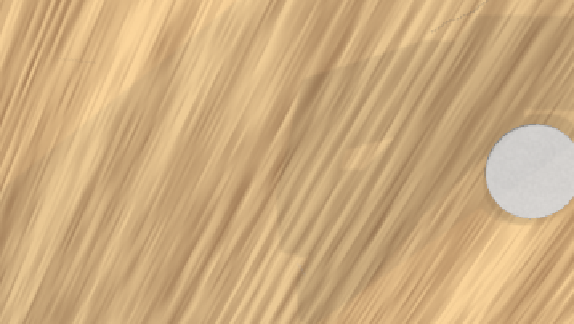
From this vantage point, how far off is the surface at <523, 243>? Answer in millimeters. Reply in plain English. 132 millimetres or so.
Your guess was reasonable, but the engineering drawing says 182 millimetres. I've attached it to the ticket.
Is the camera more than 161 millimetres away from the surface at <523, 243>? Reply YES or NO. YES
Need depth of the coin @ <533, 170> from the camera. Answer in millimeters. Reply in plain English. The depth is 175 millimetres.
